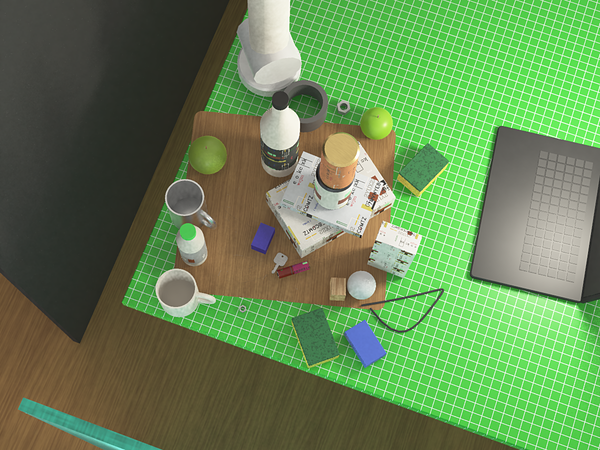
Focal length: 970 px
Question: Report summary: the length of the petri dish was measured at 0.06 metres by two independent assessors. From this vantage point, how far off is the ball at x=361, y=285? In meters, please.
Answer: 1.89 metres.

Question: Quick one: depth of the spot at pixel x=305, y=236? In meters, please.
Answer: 1.92 metres.

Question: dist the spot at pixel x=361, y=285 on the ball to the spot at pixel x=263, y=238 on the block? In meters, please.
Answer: 0.22 metres.

